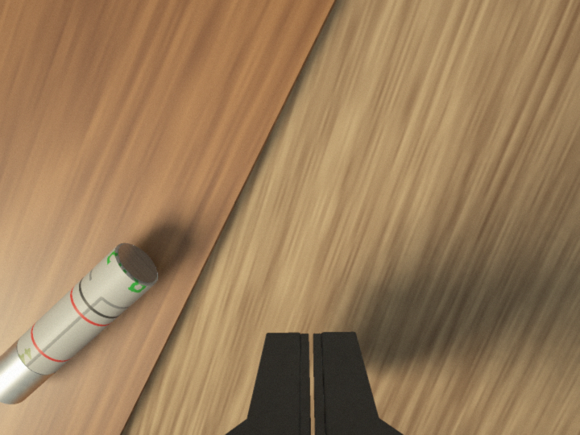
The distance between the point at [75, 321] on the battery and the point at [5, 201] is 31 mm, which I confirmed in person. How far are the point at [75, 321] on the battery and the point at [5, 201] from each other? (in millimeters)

I get 31 mm.

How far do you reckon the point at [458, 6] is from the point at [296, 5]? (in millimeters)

28 mm

